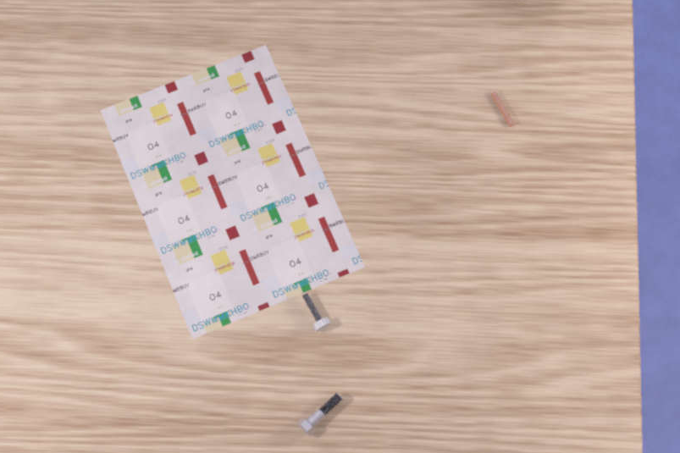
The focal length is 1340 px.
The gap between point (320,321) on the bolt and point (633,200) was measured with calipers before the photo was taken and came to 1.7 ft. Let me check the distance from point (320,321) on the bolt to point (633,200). 1.7 ft
